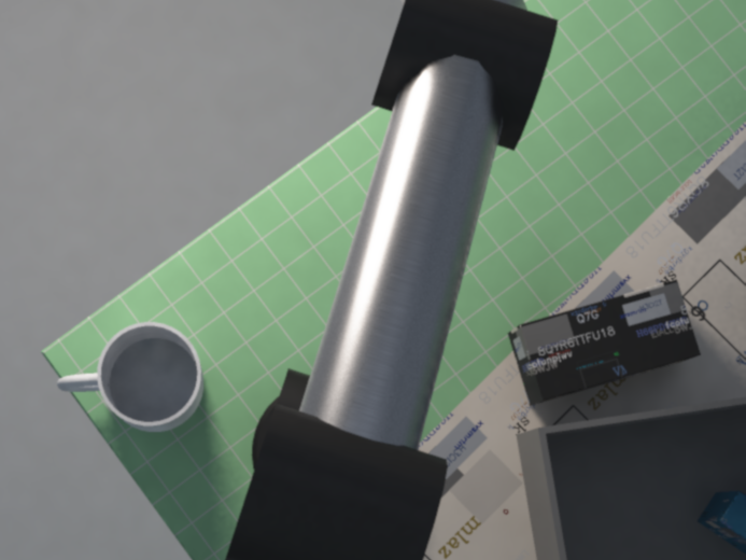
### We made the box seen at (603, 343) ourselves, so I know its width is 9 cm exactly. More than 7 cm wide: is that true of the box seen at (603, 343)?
yes

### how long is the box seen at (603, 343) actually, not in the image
20 cm end to end.

